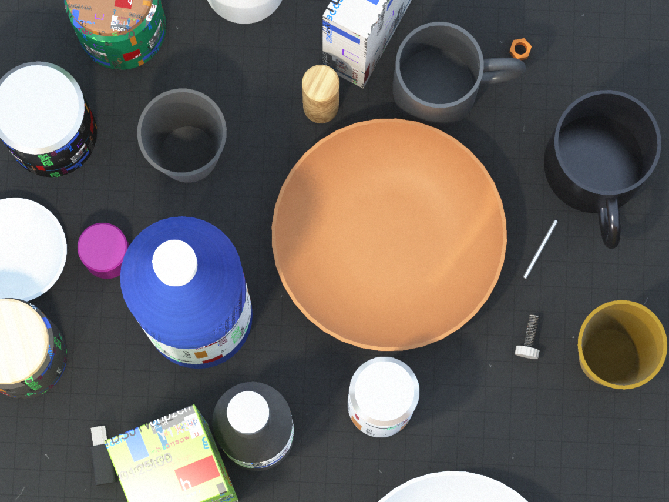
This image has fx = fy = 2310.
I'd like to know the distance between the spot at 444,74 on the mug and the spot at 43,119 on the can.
0.34m.
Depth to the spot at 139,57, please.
1.89m.
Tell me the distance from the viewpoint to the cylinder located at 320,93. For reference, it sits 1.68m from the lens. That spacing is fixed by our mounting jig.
1.68m.
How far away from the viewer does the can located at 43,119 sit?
1.66m.
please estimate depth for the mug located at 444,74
1.76m.
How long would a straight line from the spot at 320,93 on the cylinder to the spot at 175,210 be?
0.16m.
